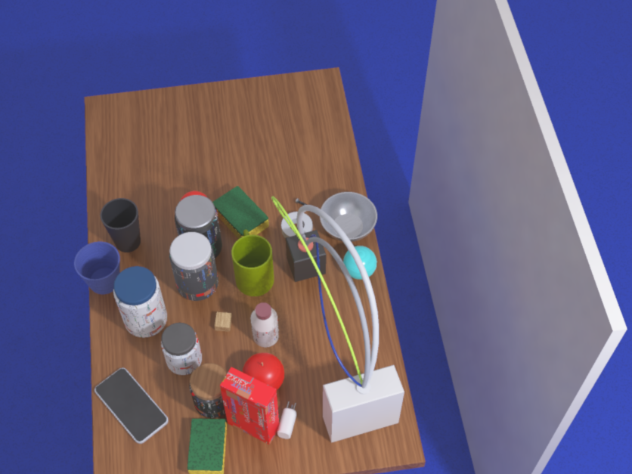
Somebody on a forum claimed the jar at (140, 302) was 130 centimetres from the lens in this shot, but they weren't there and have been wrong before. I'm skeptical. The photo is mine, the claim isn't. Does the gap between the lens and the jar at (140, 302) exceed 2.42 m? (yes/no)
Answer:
No.
